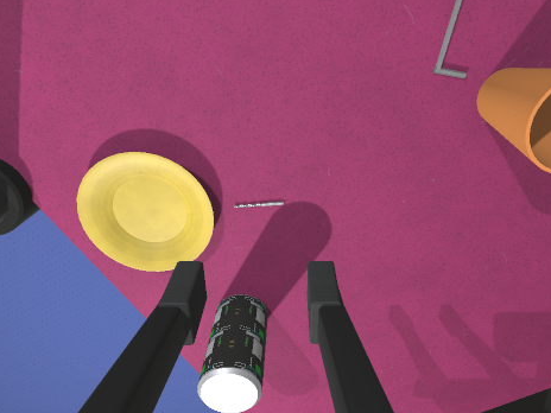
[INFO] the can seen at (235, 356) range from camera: 40.5 cm
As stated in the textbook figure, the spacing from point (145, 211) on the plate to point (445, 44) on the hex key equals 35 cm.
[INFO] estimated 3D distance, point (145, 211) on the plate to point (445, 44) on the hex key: 35 cm
